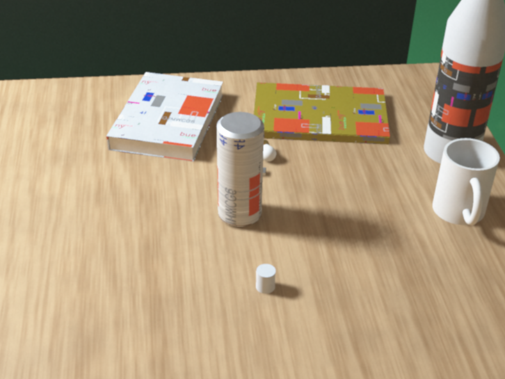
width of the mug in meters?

0.064m or so.

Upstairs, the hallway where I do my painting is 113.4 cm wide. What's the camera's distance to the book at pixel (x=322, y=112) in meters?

About 1.139m.

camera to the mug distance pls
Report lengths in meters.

The mug sits about 0.939m away.

